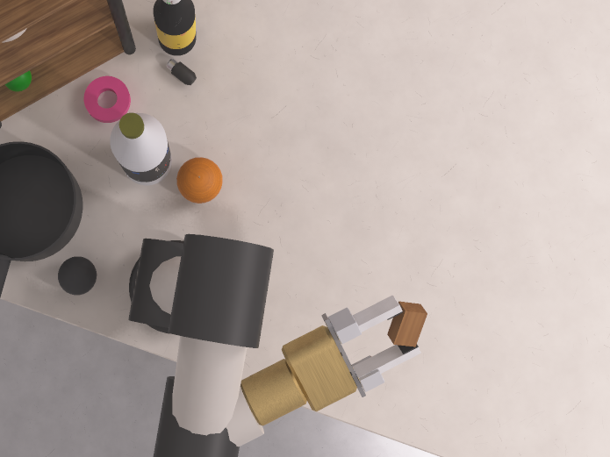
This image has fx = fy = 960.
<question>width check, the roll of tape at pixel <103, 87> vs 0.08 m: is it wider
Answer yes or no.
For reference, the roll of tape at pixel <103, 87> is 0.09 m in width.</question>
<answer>yes</answer>
